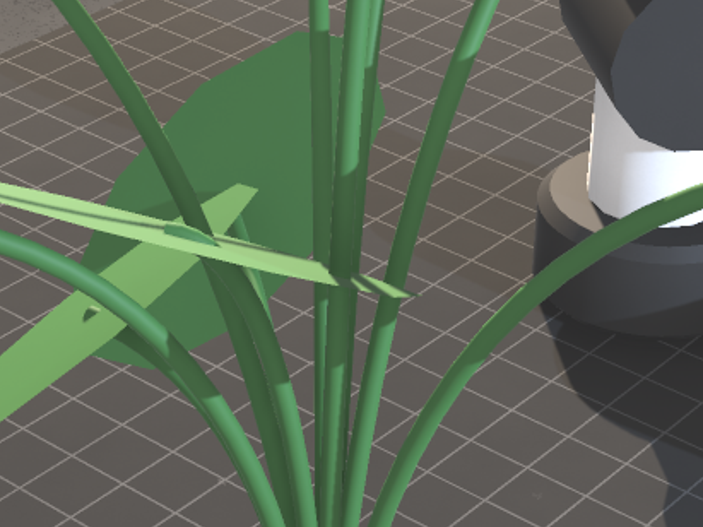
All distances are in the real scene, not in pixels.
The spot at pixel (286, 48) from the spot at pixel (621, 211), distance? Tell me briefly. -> It's about 23.4 cm.
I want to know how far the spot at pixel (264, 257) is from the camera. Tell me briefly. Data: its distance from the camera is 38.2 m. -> 38.2 m can't be right. It looks like about 38.2 cm.
